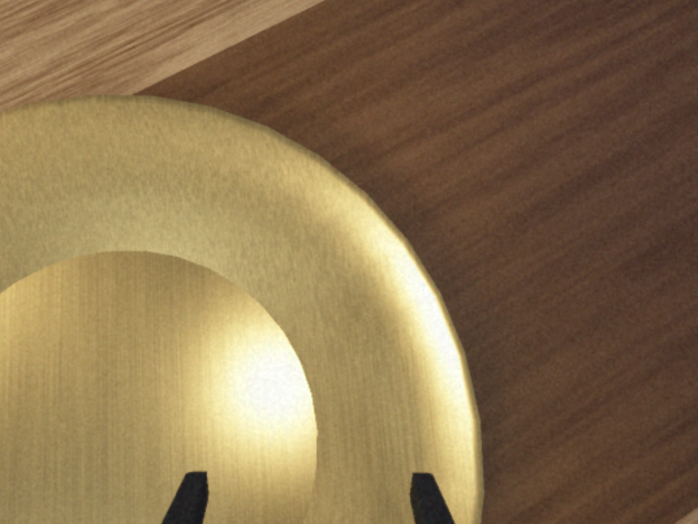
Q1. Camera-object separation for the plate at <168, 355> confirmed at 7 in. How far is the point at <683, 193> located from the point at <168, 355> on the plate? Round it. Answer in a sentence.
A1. I get 8 in.

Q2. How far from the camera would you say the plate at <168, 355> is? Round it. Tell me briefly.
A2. From what you told me, 7 in.

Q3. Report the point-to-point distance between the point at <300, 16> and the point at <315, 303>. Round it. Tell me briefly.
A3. 5 in

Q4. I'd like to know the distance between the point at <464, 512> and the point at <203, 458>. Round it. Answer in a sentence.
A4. It comes to 3 in.

